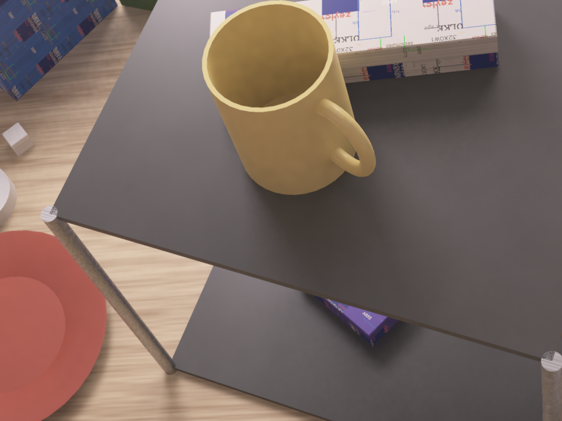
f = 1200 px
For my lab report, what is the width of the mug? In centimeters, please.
7.8
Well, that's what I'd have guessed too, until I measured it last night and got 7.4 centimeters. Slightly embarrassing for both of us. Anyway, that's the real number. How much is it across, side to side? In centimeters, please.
7.4
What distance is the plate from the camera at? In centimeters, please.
110.1
